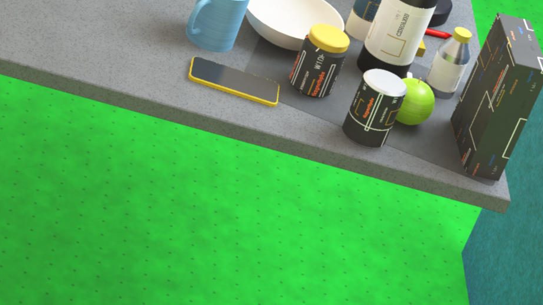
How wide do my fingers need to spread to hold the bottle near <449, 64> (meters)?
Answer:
0.05
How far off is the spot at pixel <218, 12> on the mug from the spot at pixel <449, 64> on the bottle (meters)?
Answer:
0.41
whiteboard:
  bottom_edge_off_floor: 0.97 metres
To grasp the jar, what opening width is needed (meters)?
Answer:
0.07
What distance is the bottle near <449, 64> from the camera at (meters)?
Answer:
3.58
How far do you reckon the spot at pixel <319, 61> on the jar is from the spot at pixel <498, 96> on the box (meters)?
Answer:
0.3
